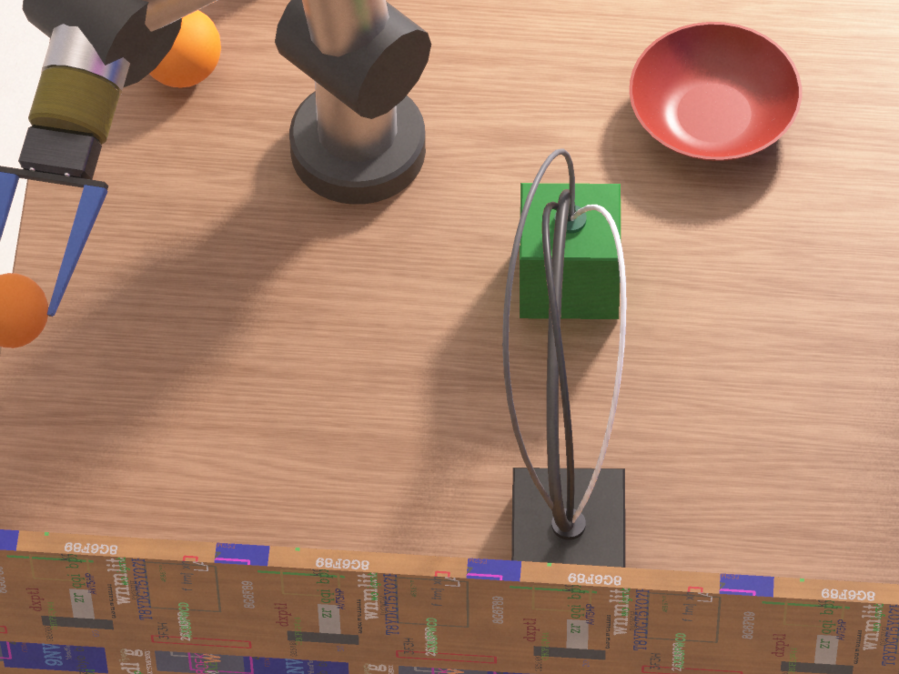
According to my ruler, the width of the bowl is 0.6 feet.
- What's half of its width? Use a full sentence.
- It works out to 0.3 feet.
